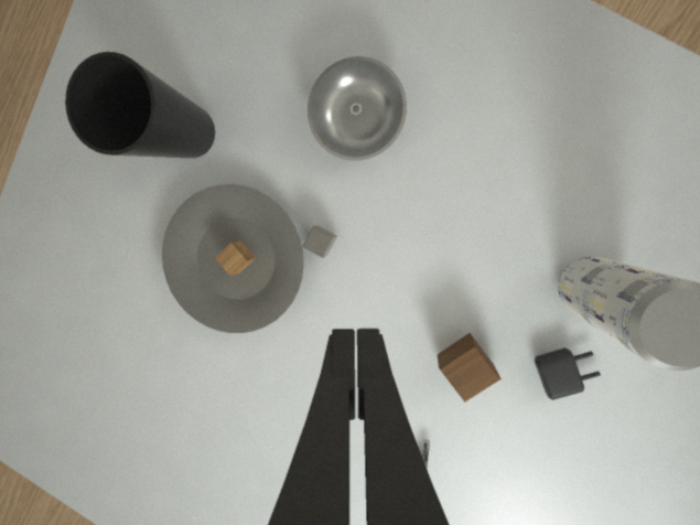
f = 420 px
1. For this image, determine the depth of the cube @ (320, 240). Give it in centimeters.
The cube @ (320, 240) sits 38 cm from the camera.
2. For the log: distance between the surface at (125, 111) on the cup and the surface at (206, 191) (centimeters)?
Straight-line distance, the surface at (125, 111) on the cup to the surface at (206, 191): 9.1 cm.
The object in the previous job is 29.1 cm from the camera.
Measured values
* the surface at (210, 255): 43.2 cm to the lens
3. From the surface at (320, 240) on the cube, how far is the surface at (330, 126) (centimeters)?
A straight line from the surface at (320, 240) on the cube to the surface at (330, 126) would be 10.7 cm long.
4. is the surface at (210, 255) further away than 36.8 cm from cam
Yes
